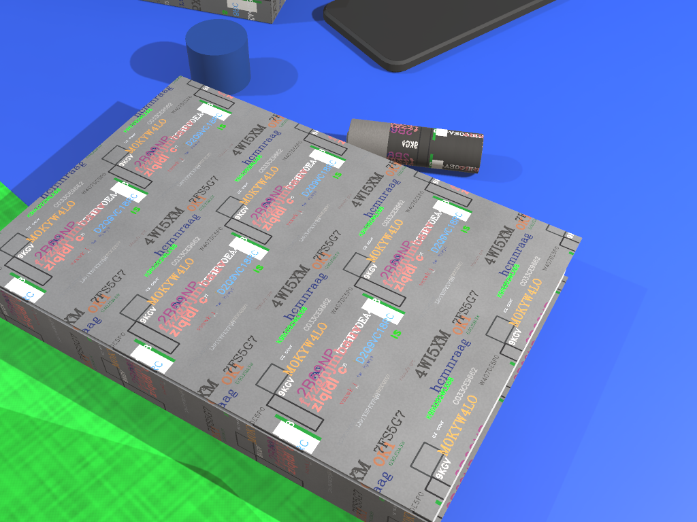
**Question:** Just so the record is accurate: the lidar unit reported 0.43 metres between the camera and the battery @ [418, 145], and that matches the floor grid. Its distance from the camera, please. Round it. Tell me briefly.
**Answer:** The battery @ [418, 145] is at a depth of 0.43 metres.

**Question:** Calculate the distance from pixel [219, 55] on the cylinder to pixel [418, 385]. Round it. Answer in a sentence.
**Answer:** The segment joining pixel [219, 55] on the cylinder and pixel [418, 385] has a length of 0.23 metres.

